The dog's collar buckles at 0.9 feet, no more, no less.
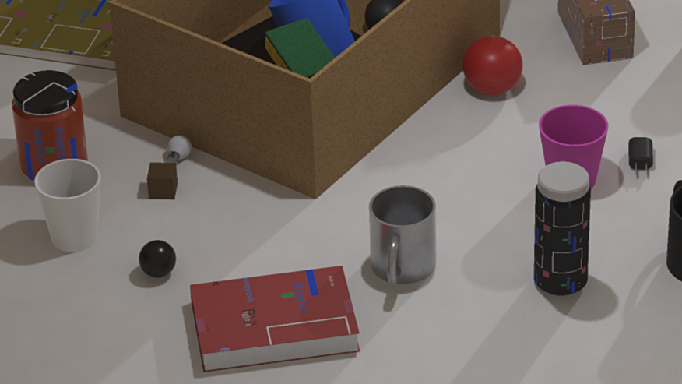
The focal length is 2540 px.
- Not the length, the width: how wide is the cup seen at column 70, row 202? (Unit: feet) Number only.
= 0.2
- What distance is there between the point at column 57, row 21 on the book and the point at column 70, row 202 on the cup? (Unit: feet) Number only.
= 1.5
